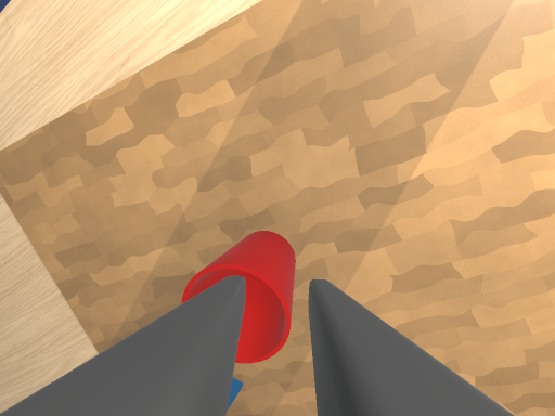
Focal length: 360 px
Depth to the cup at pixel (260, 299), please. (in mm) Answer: Around 296 mm.
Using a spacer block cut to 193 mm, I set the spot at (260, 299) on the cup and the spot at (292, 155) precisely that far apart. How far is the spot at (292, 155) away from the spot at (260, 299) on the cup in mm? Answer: According to the information above, 193 mm.
